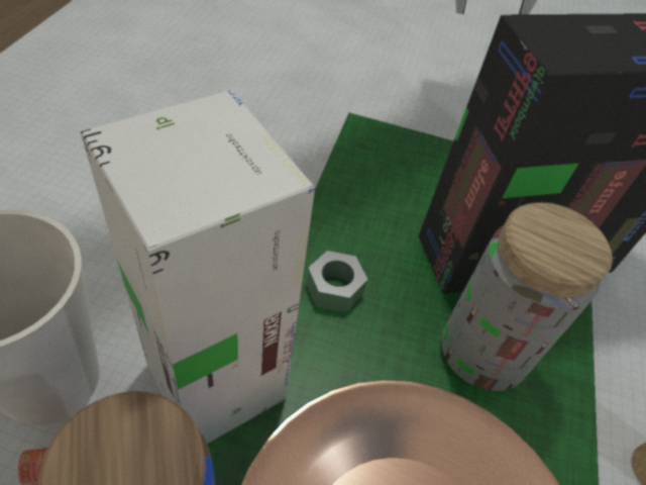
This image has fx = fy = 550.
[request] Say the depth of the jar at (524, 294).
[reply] That's 300 mm.
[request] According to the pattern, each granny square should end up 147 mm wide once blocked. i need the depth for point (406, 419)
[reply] Around 349 mm.
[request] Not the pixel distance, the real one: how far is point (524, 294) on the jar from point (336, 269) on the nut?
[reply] The distance is about 159 mm.
